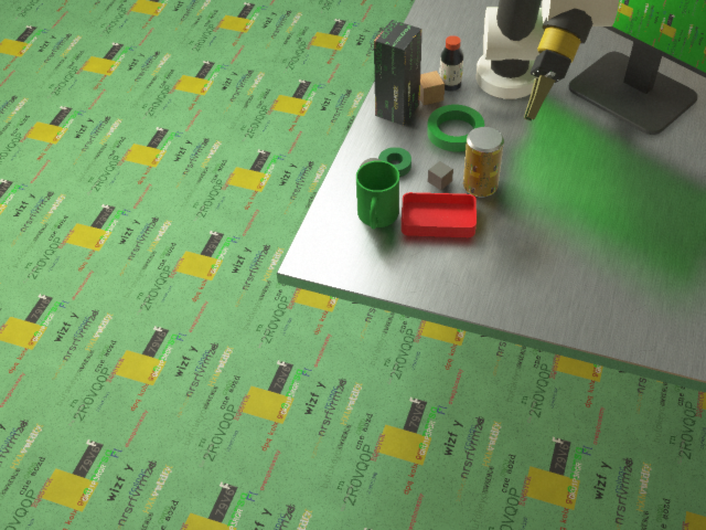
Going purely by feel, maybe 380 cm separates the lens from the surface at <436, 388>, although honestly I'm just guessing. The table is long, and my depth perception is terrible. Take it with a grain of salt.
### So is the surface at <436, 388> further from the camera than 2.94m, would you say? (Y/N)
N

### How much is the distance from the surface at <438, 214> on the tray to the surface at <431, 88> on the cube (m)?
0.31

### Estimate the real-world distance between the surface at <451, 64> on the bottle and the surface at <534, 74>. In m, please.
0.32

